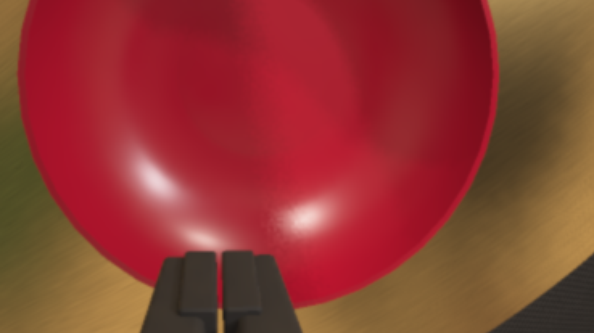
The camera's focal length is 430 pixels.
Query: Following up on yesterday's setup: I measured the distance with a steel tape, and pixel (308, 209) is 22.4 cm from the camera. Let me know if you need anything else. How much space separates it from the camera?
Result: 22.4 cm
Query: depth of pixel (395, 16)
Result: 20.3 cm
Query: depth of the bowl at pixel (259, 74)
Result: 20.8 cm
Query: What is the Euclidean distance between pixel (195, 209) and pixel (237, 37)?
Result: 8.8 cm
